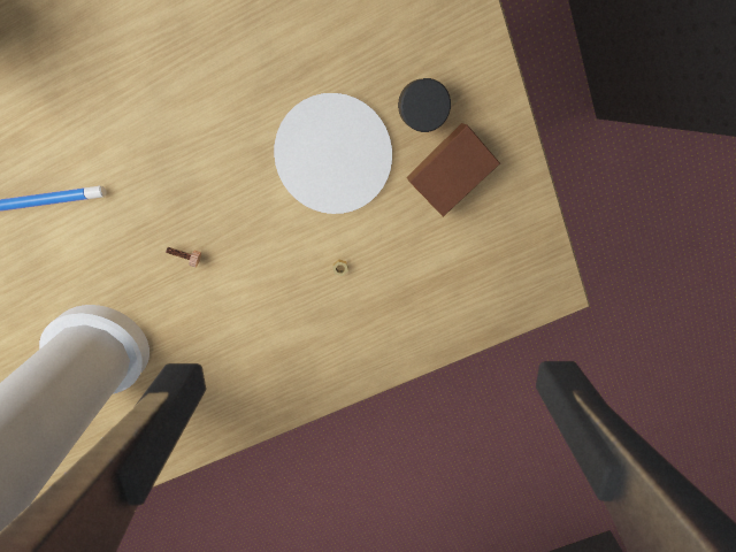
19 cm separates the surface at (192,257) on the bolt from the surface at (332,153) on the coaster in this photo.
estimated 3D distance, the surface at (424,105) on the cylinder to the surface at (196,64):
22 cm
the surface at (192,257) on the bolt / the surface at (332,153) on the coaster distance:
19 cm
